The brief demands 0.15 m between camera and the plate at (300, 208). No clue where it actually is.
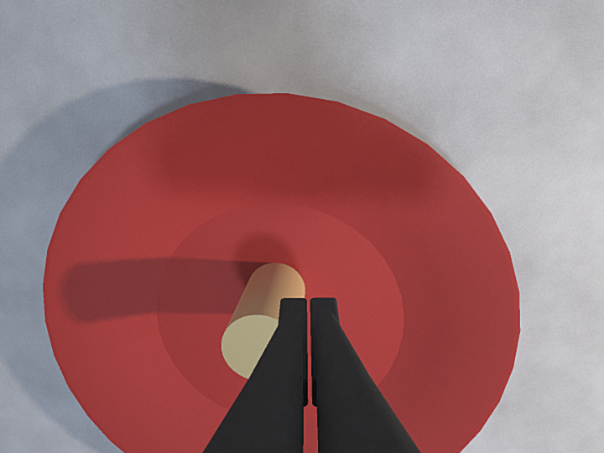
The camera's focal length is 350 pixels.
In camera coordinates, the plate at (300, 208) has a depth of 0.191 m.
